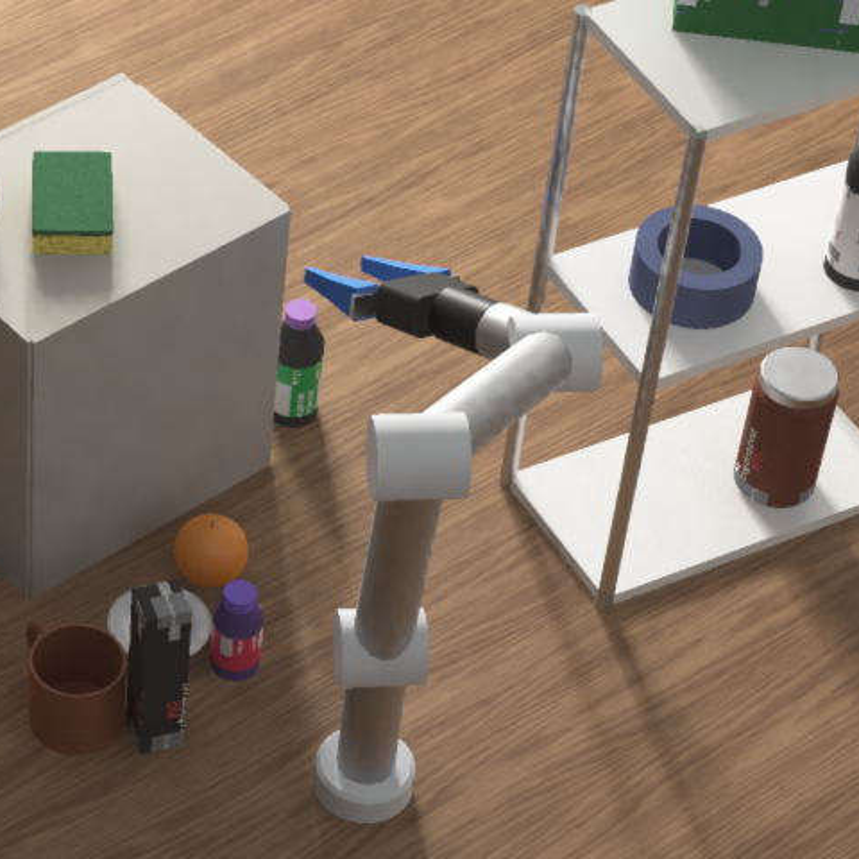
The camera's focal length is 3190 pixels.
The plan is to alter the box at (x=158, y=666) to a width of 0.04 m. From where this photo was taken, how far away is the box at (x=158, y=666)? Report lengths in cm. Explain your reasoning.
True span: about 5.1 cm
Endpoints: (130, 665), (187, 667)
Span in the image = sqrt((187 - 130)^2 + (667 - 665)^2) = 57 px
Distance = focal length * true span / span in the image = 3190 * 5.1 / 57 = 285.4 cm
